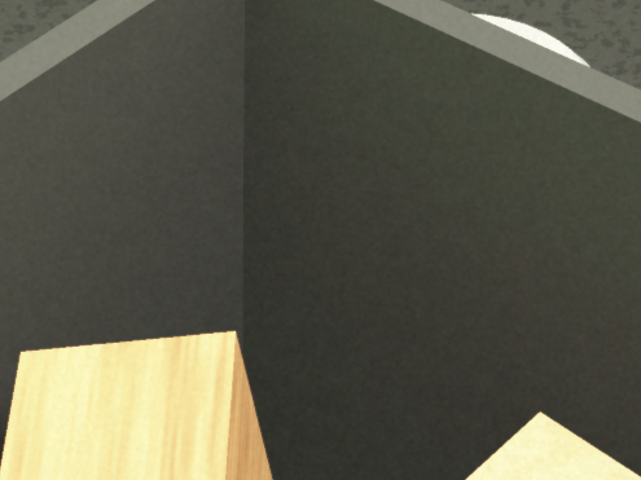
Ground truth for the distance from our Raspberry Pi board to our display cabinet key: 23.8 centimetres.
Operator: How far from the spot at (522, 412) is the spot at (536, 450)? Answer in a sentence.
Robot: They're about 10 centimetres apart.
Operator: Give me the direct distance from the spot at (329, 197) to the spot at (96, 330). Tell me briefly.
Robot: Estimated: 6 centimetres.
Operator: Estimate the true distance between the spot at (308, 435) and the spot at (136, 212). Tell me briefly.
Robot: 9.5 centimetres
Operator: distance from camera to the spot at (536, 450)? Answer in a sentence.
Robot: I'd estimate 37.7 centimetres.
